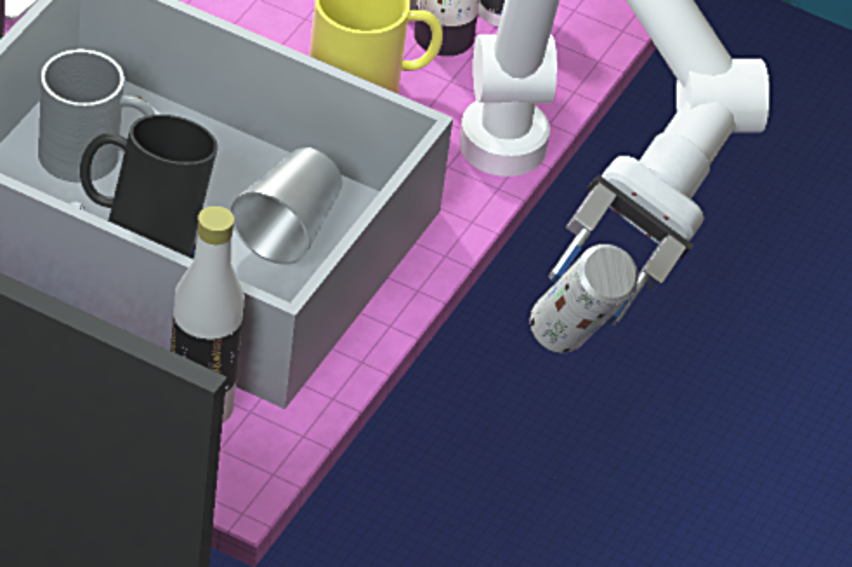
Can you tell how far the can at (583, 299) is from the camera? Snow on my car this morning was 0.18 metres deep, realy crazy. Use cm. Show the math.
Actual size ≈ 5.1 cm
Edges: (563, 277), (605, 320)
Apparent size = sqrt((605 - 563)^2 + (320 - 277)^2) = 60 px
Focal length ≈ 4080 px
Distance from the camera = focal length * actual size / apparent size = 4080 * 5.1 / 60 = 346.8 cm
